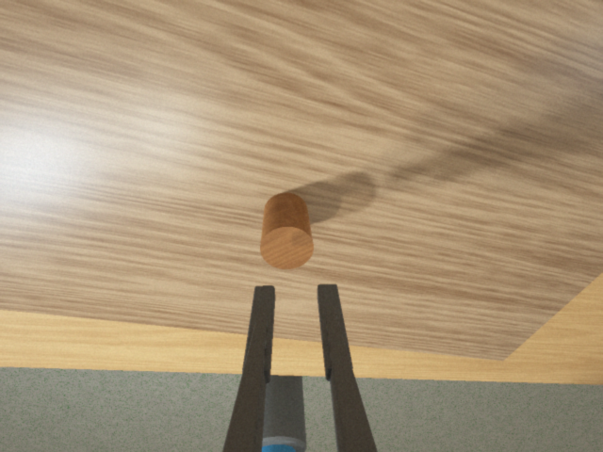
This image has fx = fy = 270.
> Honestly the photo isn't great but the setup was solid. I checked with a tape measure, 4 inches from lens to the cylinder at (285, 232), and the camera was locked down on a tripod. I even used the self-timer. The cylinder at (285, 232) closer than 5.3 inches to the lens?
Yep
